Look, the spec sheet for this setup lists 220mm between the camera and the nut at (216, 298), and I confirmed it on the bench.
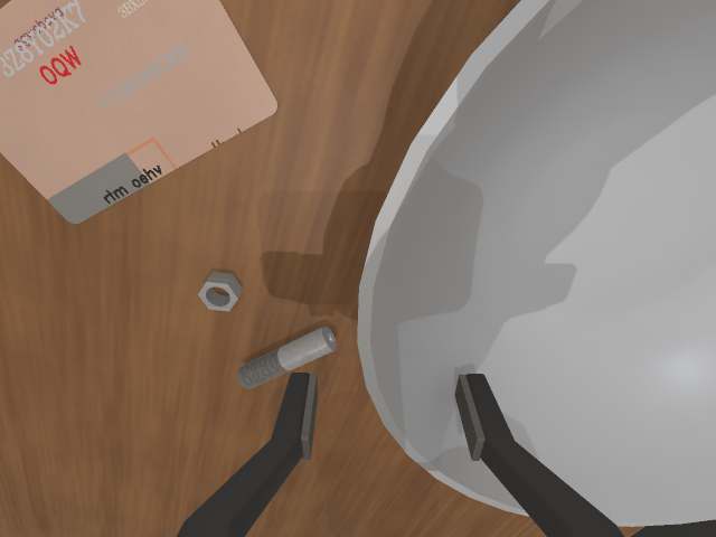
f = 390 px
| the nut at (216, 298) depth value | 220mm. |
